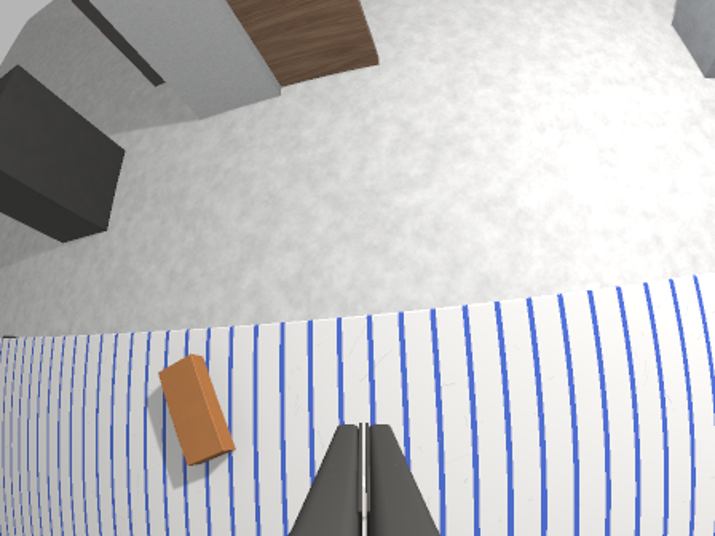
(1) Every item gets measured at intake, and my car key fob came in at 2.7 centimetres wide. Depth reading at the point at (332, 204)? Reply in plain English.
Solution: It's about 138.6 centimetres away.
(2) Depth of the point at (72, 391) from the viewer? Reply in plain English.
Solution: It's about 44.1 centimetres away.
